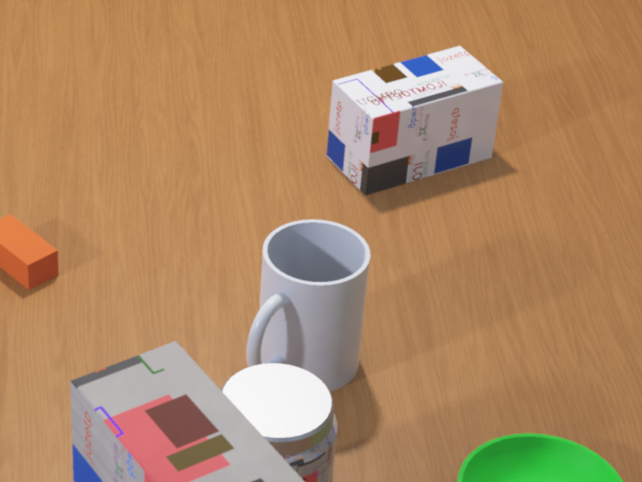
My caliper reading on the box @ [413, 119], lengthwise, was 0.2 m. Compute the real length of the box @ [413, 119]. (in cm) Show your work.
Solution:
Real size = 20.0 cm (your figure)
So the length is 20.0 cm.
